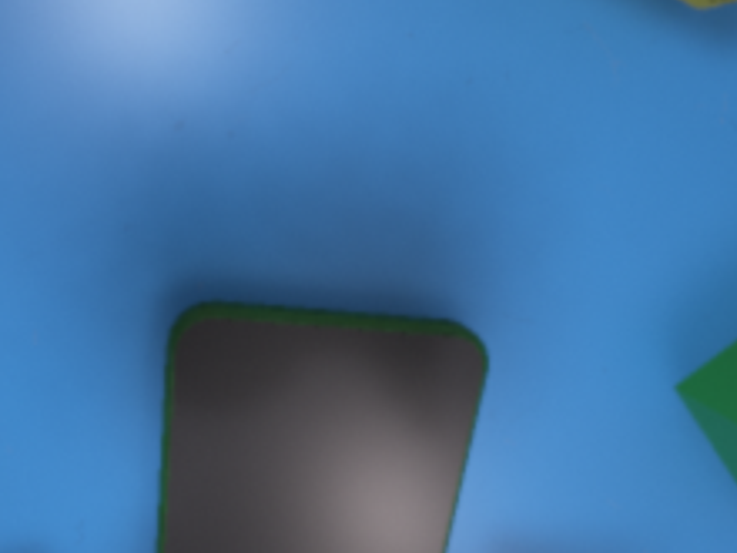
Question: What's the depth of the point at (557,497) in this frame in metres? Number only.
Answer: 0.168

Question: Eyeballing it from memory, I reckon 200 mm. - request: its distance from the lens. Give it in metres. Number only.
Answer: 0.168

